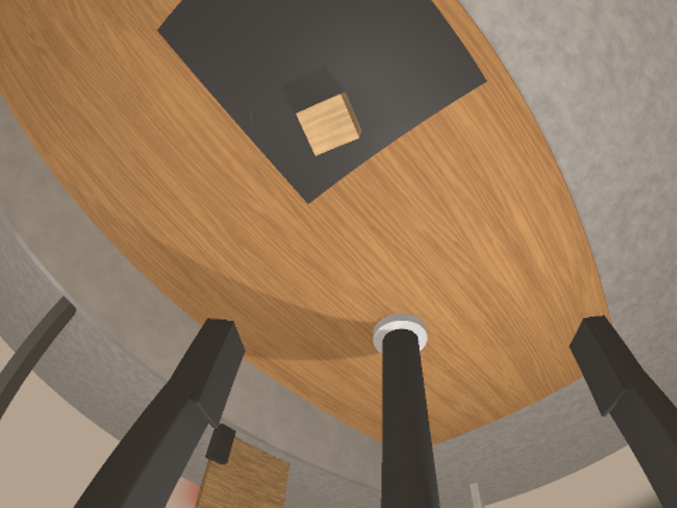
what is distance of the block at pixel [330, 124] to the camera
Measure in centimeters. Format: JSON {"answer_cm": 31.3}
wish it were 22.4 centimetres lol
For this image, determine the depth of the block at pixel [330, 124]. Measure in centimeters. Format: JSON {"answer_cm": 31.3}
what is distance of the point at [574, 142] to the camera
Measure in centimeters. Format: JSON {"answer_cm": 84.6}
